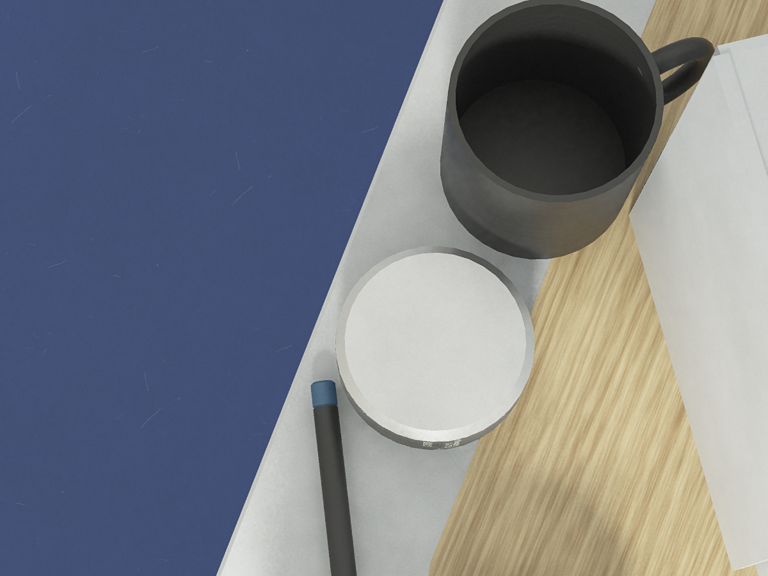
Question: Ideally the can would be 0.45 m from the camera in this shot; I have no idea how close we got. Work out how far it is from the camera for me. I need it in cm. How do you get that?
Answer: Physical span ≈ 8.4 cm
Edges: (344, 303), (522, 391)
Span in the image = sqrt((522 - 344)^2 + (391 - 303)^2) = 199 px
Focal length ≈ 1740 px
Distance from the camera = focal length * physical span / span in the image = 1740 * 8.4 / 199 = 73.4 cm
